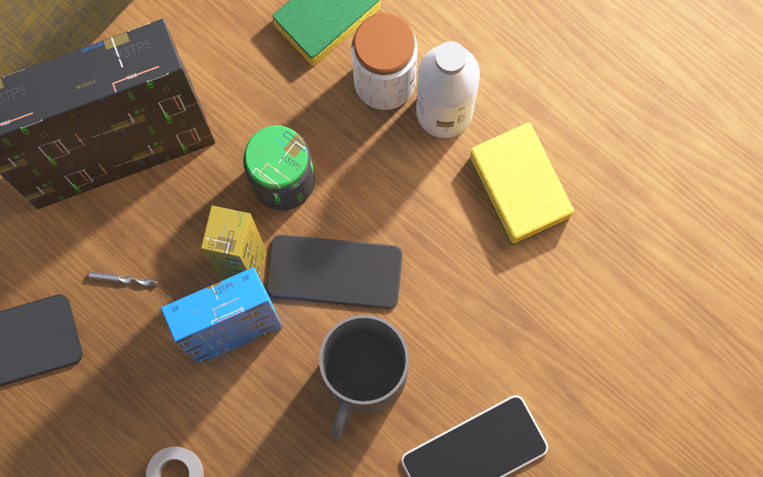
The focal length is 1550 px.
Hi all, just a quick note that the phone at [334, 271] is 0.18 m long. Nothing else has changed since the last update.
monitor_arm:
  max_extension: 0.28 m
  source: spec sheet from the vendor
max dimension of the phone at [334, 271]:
0.18 m
